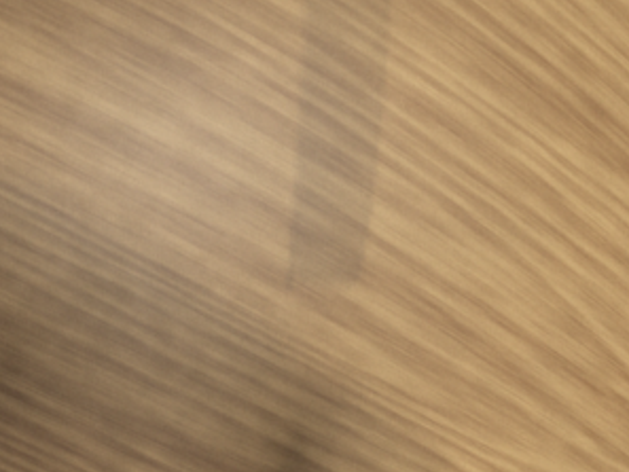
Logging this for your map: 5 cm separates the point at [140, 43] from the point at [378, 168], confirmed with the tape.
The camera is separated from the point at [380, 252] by 16 cm.
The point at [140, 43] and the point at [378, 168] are 5 cm apart.
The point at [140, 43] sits 13 cm from the camera.
